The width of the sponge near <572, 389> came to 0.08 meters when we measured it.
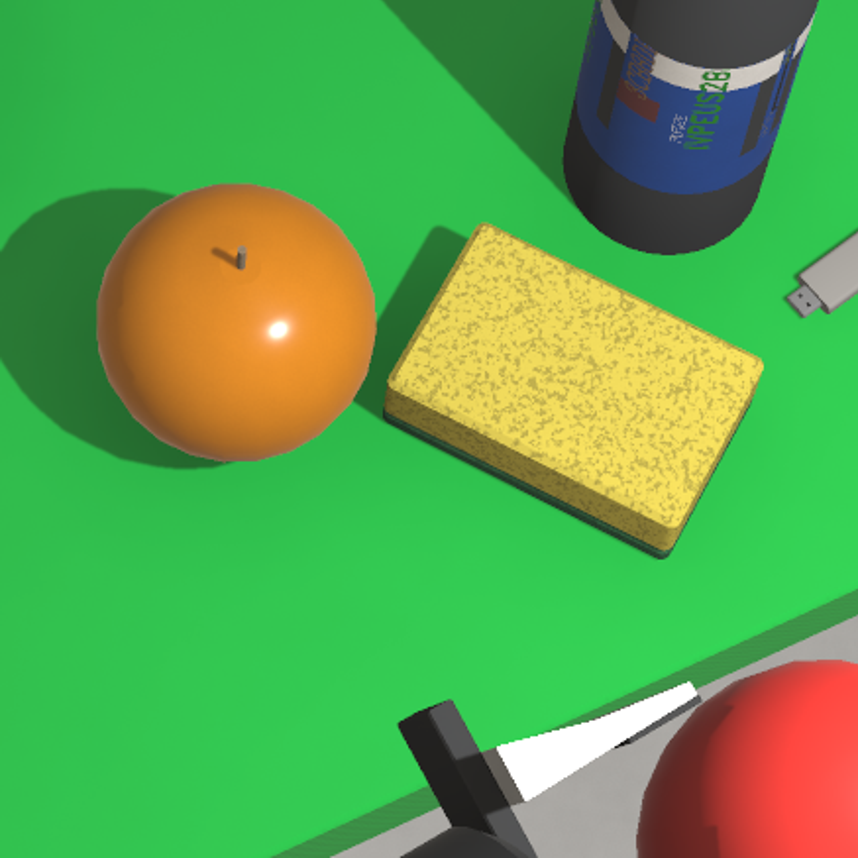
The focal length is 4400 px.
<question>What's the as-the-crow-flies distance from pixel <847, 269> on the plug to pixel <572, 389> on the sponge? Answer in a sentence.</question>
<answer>I get 0.13 meters.</answer>
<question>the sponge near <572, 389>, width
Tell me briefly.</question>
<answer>0.08 meters</answer>
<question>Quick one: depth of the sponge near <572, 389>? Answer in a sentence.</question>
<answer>The camera is 1.57 meters from the sponge near <572, 389>.</answer>
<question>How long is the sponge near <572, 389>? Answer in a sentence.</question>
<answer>It's 0.12 meters long.</answer>
